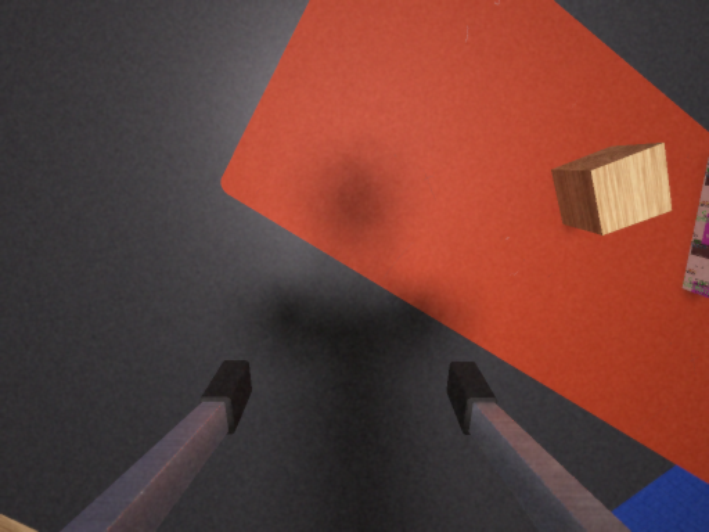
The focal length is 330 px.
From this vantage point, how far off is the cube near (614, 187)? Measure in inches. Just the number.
8.3
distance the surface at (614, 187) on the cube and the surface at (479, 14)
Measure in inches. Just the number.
5.7
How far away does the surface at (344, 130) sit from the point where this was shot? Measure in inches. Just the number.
9.5
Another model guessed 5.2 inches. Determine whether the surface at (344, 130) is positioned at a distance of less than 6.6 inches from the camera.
no
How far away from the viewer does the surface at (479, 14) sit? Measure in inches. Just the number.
8.7
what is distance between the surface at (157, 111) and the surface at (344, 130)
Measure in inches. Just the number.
5.4
